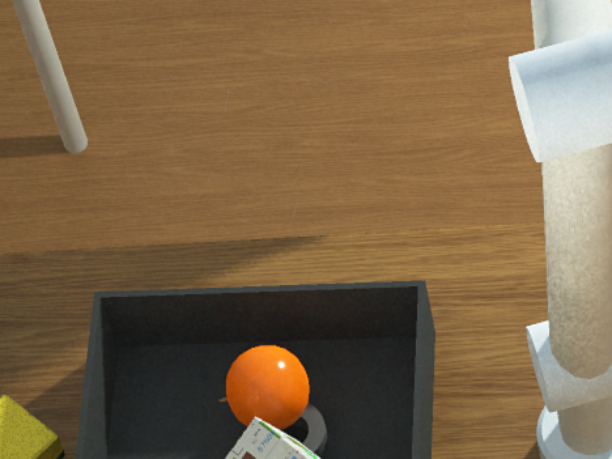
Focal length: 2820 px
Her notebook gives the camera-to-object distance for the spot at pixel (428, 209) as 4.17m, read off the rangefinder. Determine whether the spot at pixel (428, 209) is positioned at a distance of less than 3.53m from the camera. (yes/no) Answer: no
